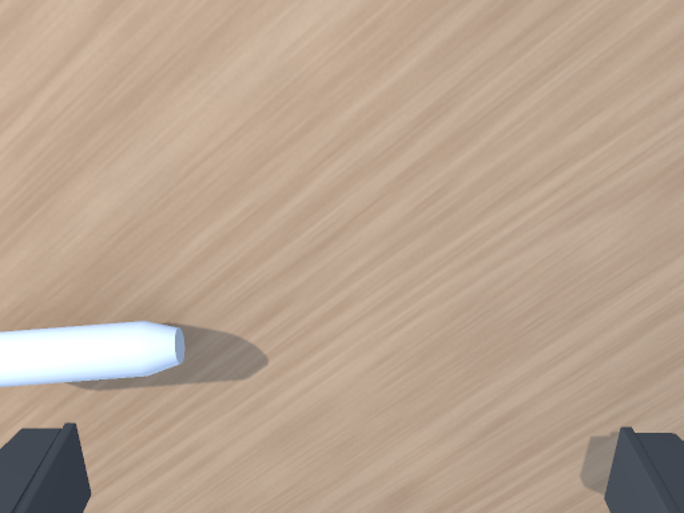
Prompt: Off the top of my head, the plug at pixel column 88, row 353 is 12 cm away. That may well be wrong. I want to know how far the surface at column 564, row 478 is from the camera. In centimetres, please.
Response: 15.9 cm, roughly.

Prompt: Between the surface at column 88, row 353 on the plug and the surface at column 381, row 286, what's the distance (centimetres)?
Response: Close to 6 cm.

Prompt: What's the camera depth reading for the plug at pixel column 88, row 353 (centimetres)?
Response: Close to 13.2 cm.

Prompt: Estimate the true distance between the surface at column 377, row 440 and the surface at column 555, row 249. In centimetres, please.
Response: ~5.9 cm

